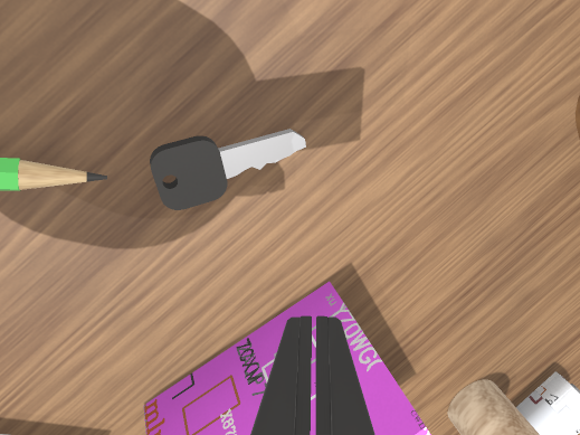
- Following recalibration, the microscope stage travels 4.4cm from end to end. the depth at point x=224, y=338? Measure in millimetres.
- about 170 millimeters
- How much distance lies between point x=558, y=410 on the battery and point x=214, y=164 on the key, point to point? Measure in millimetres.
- about 209 millimeters
